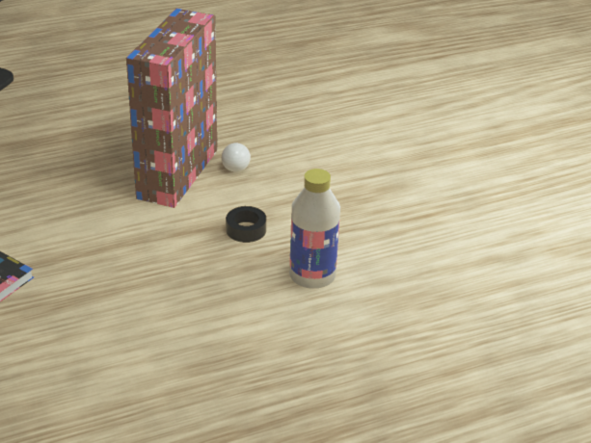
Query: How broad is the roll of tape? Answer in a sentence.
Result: I'd say 5.1 centimetres.
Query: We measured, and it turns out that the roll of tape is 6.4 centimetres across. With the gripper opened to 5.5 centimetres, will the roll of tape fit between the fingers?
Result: No
